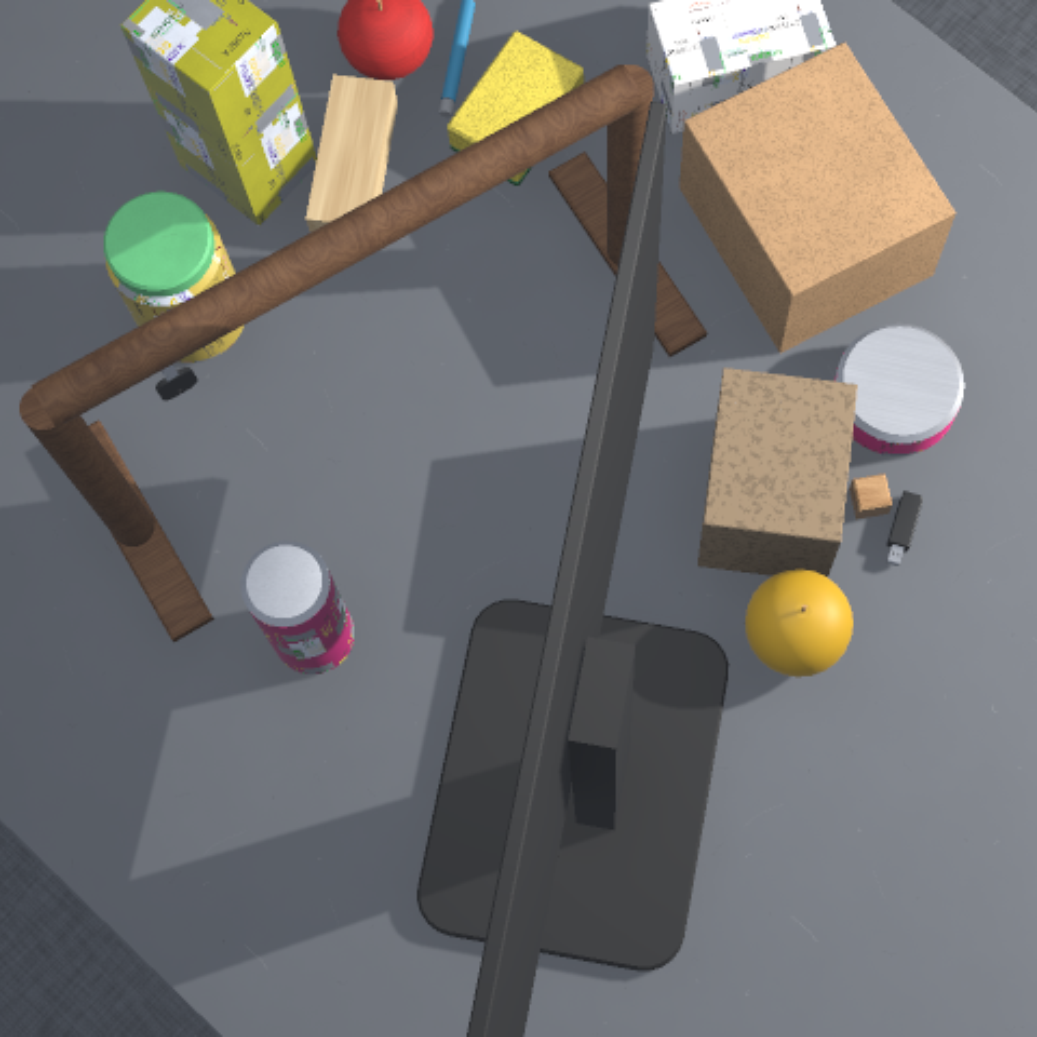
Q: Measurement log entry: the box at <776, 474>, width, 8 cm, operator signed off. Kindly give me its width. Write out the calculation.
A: True size = 8.0 cm (your figure)
No estimate is needed, so the answer is 8.0 cm.
